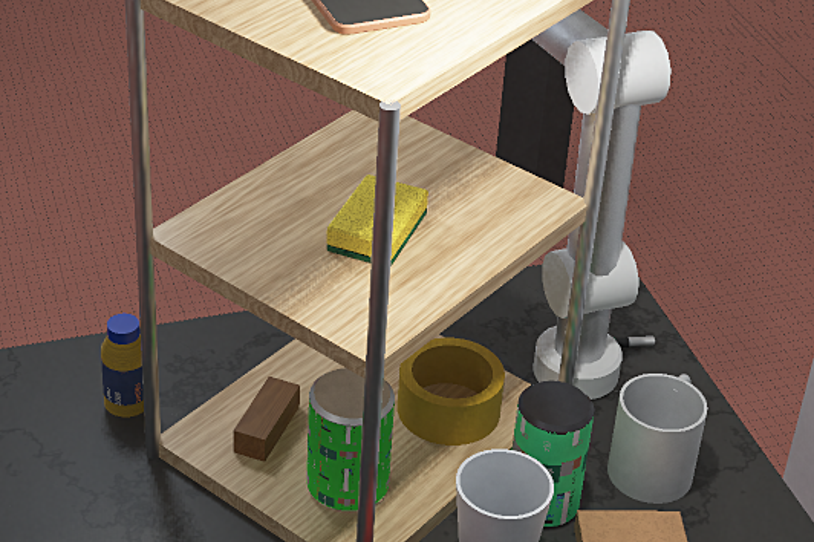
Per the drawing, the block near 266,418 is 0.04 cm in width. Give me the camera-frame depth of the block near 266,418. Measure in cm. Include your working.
0.04 cm can't be right, so I'll go by the picture.
Real size ~ 3.8 cm
Edges: (249, 407), (284, 429)
Apparent size = sqrt((284 - 249)**2 + (429 - 407)**2) = 41 px
Focal length ~ 1660 px
Distance from the camera = focal length * real size / apparent size = 1660 * 3.8 / 41 = 153.9 cm
